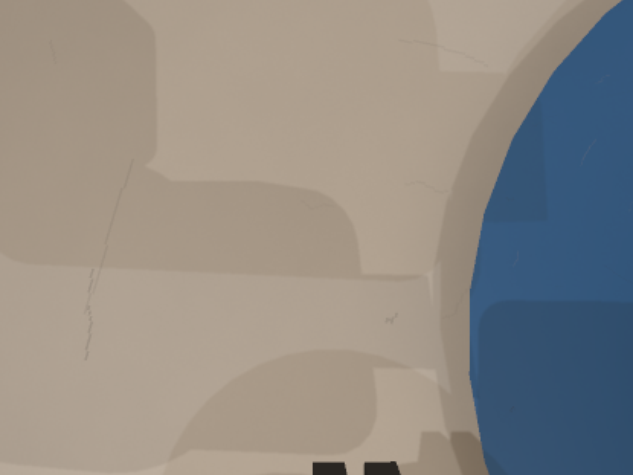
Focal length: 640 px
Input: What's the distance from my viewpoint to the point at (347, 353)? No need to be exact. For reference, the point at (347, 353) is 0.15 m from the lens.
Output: 0.15 m.
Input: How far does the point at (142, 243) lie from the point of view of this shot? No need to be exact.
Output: About 0.16 m.
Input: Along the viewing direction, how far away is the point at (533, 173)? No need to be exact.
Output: About 0.14 m.
